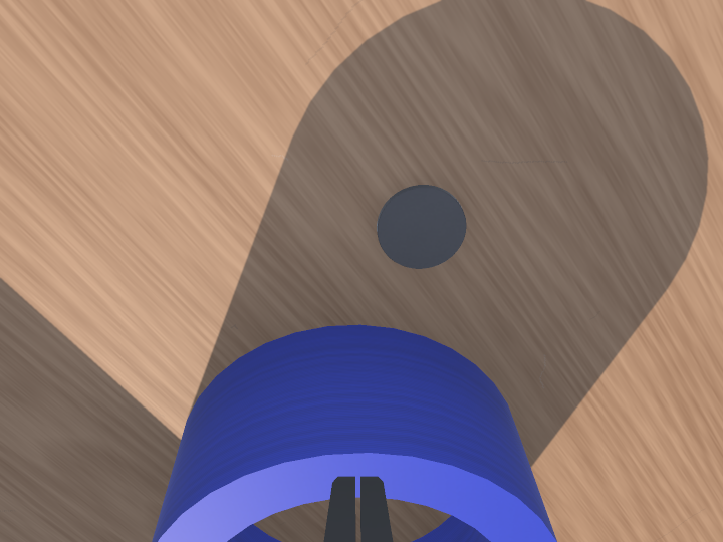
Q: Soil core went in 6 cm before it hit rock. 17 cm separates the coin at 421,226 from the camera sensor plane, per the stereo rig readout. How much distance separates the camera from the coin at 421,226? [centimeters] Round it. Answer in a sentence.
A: The distance between the lens and the coin at 421,226 is 17 cm.
